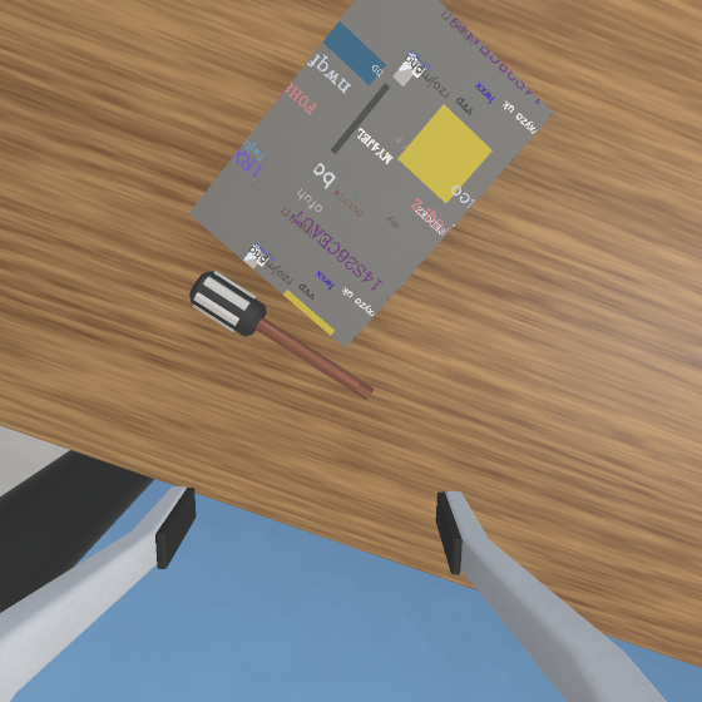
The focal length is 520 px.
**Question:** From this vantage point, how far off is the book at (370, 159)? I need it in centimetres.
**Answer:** 28.8 cm

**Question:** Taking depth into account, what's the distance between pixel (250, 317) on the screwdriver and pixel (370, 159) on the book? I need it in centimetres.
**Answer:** 11.4 cm

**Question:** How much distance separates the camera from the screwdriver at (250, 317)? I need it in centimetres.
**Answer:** 30.5 cm

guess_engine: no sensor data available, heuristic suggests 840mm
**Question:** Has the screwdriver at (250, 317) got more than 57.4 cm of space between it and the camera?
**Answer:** No

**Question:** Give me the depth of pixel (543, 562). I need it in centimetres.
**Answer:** 35.6 cm

